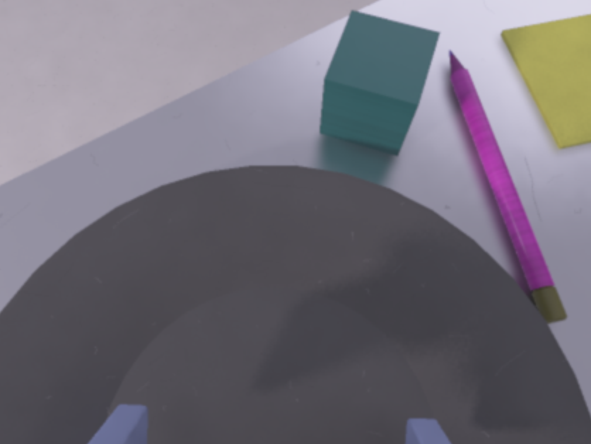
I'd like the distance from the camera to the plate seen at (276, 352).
around 17 cm

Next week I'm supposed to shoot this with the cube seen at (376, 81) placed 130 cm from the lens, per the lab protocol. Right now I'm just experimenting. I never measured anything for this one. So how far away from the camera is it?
around 17.7 cm

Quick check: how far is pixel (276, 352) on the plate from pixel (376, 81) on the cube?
around 11.1 cm

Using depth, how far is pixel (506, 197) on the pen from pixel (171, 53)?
around 127.4 cm

